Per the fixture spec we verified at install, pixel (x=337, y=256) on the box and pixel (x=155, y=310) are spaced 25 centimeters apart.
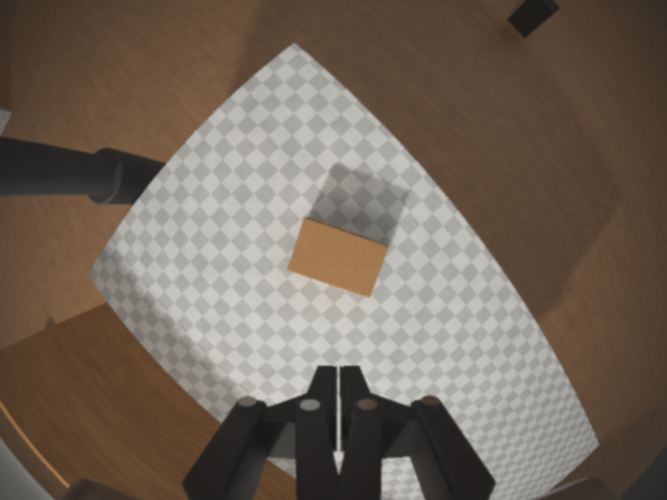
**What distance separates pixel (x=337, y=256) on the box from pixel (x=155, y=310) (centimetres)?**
25 centimeters

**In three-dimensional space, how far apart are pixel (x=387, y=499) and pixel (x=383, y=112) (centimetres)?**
102.5 centimeters

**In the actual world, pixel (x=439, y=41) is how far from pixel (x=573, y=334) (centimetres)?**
133.5 centimeters

